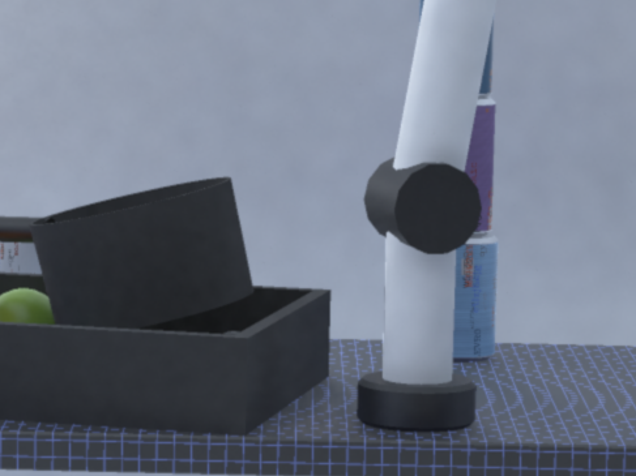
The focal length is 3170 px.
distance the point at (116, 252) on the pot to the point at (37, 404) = 0.5 feet
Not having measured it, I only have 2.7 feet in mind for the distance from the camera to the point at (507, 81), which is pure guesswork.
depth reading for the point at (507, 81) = 10 feet
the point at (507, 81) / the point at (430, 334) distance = 2.2 feet
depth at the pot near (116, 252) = 8.3 feet
